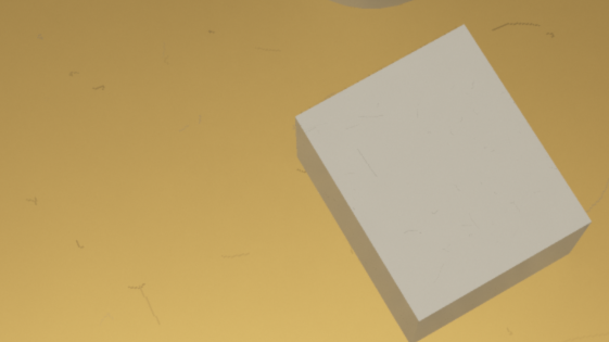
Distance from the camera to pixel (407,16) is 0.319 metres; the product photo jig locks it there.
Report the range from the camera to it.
Depth: 0.319 metres.
